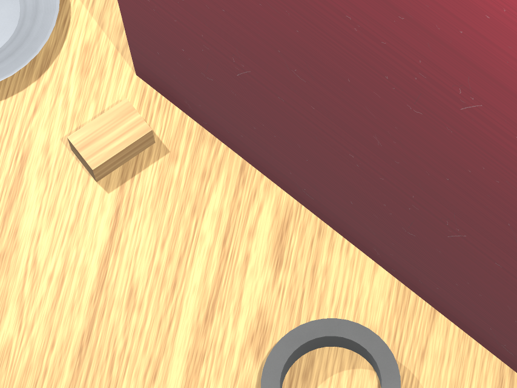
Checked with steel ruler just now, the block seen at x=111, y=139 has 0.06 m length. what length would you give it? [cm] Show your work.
Actual size = 6.0 cm (from the question)
So the length is 6.0 cm.
